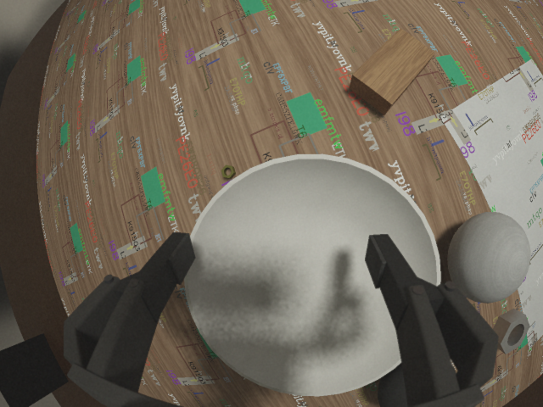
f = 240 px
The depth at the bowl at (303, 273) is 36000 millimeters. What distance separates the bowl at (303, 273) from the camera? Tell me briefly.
Roughly 170 millimeters. The 36000 millimeters figure must have the wrong number or unit.

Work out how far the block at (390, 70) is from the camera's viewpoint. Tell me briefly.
It's about 142 millimeters away.

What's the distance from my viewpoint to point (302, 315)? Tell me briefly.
I'd estimate 169 millimeters.

